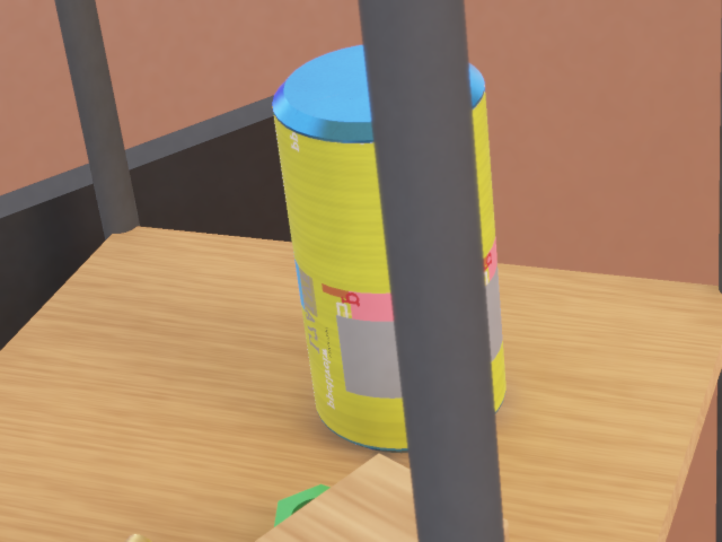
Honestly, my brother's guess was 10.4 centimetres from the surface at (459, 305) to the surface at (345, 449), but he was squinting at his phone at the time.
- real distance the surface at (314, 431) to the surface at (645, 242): 231 centimetres
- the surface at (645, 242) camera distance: 280.8 centimetres
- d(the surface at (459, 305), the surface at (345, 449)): 29 centimetres
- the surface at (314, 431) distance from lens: 55.7 centimetres
